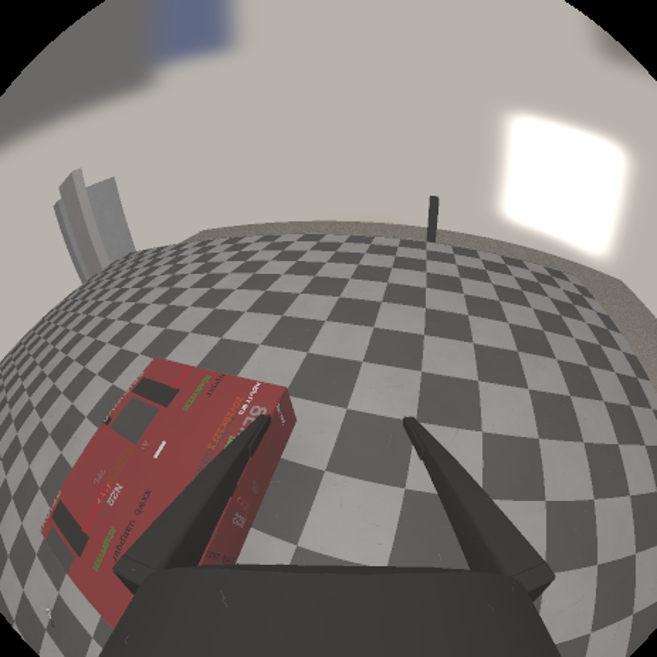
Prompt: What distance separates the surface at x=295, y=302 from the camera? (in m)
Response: about 0.318 m

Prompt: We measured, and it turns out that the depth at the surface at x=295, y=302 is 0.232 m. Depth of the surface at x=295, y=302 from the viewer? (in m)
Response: 0.232 m

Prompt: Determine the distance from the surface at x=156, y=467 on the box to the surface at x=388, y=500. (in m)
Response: about 0.101 m

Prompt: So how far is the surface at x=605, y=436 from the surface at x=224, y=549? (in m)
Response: about 0.221 m

